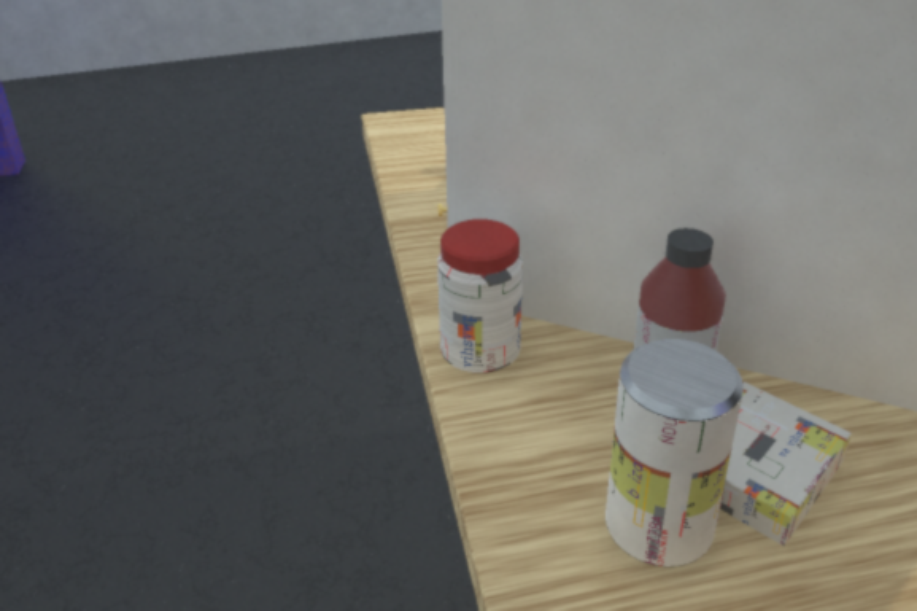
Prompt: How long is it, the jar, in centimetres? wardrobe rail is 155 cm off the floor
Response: about 11.4 cm

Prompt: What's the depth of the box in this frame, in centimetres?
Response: about 53.4 cm

